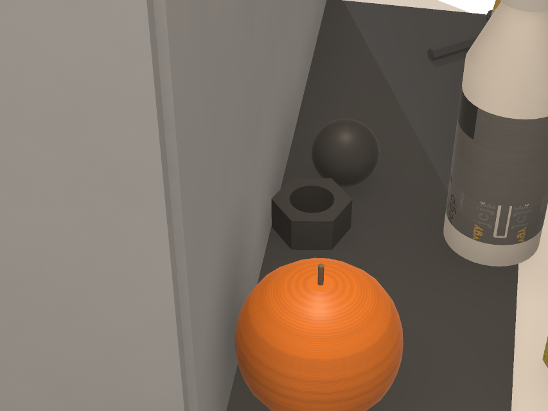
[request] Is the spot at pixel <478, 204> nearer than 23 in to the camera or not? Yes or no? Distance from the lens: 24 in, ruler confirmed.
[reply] No.
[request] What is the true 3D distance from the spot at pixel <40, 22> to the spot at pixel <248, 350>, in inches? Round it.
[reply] 9
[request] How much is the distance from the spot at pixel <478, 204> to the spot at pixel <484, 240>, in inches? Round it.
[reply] 1
